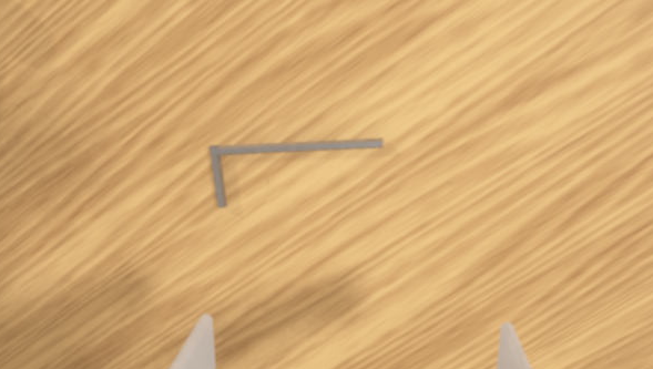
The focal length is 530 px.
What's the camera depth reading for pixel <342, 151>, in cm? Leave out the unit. 22.7
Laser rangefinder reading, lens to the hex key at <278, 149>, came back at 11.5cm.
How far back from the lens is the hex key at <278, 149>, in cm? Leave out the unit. 11.5
